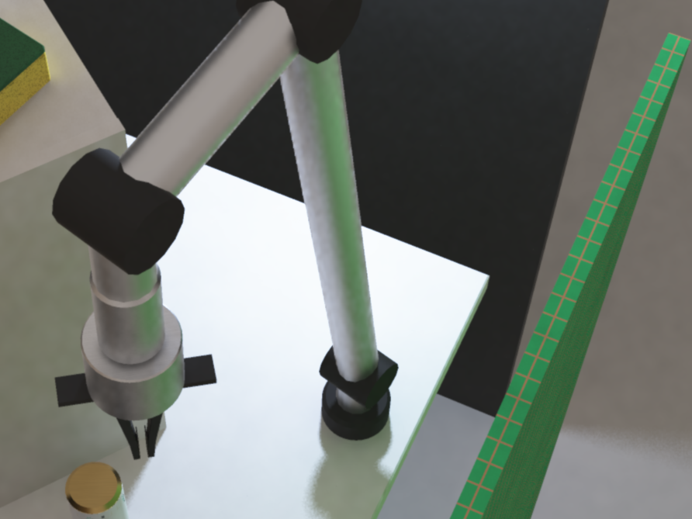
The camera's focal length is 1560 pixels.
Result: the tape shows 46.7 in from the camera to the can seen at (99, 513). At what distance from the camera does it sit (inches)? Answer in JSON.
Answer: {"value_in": 46.7}
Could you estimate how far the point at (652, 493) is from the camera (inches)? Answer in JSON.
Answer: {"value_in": 81.4}
